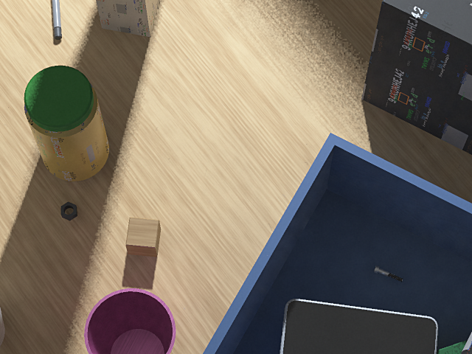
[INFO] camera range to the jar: 46.1 inches.
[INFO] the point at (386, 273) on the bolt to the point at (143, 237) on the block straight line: 9.8 inches.
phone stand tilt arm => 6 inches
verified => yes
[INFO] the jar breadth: 2.7 inches.
